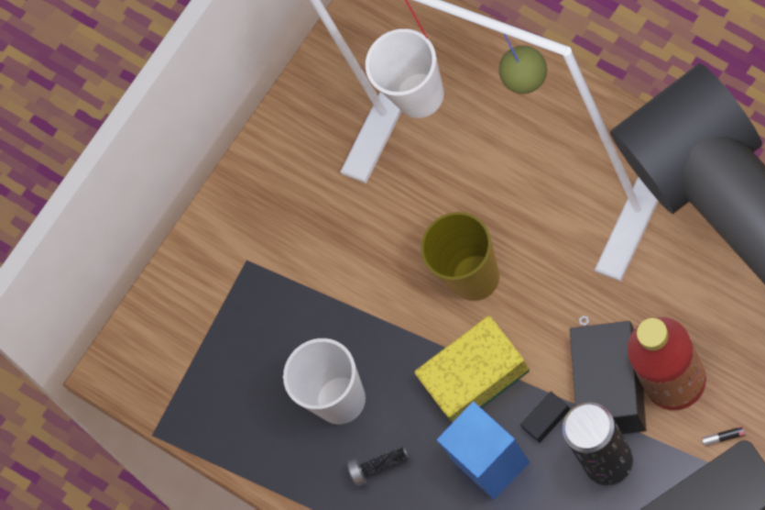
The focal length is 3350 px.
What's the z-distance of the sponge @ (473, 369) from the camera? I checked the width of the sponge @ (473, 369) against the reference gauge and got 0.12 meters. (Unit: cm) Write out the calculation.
Actual size = 12.0 cm (as stated)
Edges: (434, 399), (510, 343)
Apparent size = √((510 - 434)² + (399 - 343)²) = 94 px
Distance from the camera = focal length · actual size / apparent size = 3350 · 12.0 / 94 = 427.7 cm
